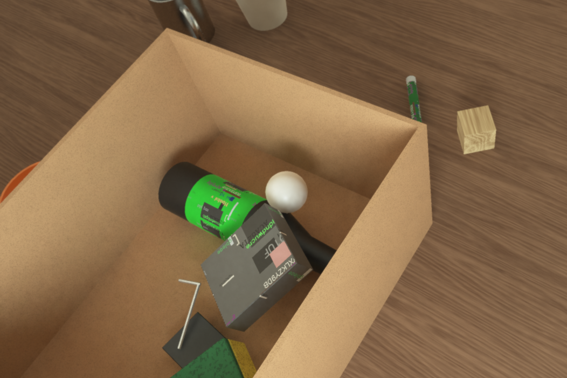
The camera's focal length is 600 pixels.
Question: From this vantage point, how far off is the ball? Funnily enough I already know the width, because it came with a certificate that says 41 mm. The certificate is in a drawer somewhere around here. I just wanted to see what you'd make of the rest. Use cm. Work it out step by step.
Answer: Real size = 4.1 cm (your figure)
Edges: (268, 181), (304, 202)
Apparent size = √((304 − 268)² + (202 − 181)²) = 42 px
Distance = focal length × real size / apparent size = 600 × 4.1 / 42 = 58.6 cm
